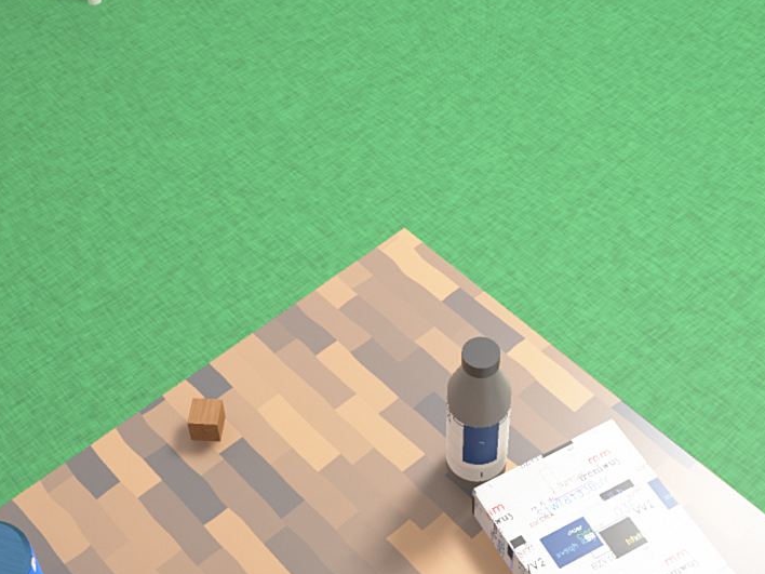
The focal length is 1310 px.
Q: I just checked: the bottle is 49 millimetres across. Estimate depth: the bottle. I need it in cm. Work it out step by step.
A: Actual span = 4.9 cm (given)
Opposite edges: (446, 412), (508, 415)
Span in the image = √((508 − 446)² + (415 − 412)²) = 62 px
Distance = focal length × actual span / span in the image = 1310 × 4.9 / 62 = 103.5 cm
